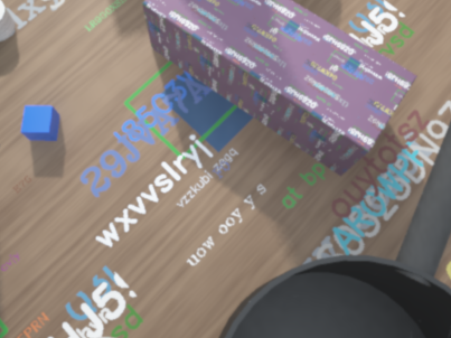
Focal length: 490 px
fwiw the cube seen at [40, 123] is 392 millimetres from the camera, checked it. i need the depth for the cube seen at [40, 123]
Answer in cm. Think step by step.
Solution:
Depth ~ 39.2 cm (your figure)
So the depth is 39.2 cm.
